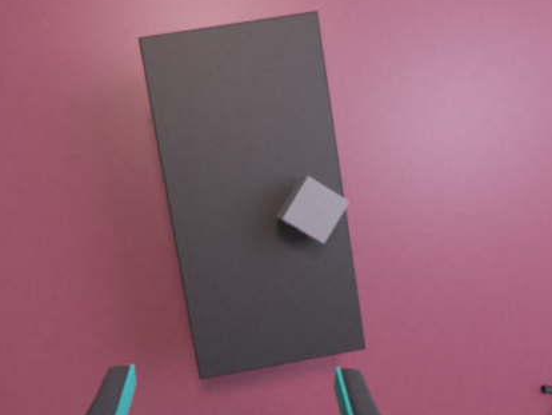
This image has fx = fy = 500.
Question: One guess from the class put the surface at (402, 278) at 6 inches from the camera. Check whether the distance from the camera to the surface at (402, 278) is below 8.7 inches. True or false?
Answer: false

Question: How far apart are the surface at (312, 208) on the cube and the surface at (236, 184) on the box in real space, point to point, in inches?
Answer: 1.5 inches

